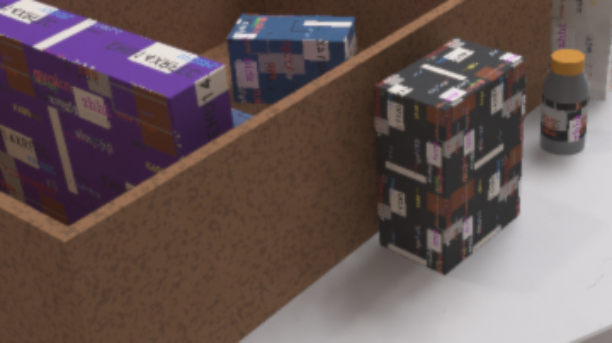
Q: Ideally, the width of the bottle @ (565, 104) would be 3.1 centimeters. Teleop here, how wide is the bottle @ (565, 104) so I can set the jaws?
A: 4 centimeters
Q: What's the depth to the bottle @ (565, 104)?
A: 97.9 centimeters
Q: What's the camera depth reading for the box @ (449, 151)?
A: 80.1 centimeters
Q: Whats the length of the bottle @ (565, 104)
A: 10.2 centimeters
